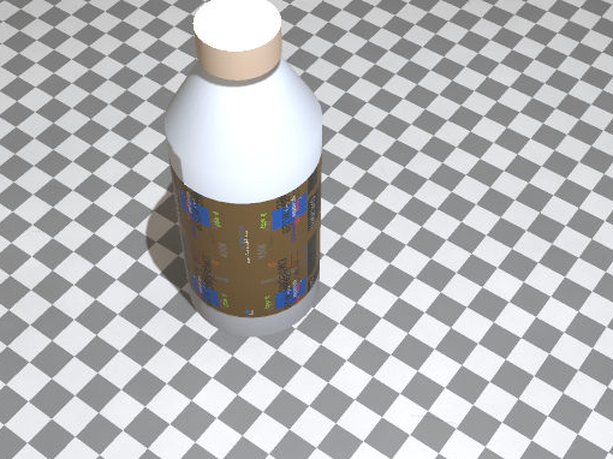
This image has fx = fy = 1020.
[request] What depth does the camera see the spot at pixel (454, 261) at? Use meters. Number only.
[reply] 0.472
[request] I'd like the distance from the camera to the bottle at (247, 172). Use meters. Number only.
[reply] 0.364
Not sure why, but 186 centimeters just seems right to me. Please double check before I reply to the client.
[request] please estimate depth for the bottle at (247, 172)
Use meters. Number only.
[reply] 0.364
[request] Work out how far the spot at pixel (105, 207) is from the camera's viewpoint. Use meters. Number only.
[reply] 0.492
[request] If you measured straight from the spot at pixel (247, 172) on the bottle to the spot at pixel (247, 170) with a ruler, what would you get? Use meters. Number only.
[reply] 0.001
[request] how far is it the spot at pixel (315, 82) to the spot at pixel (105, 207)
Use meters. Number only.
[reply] 0.134
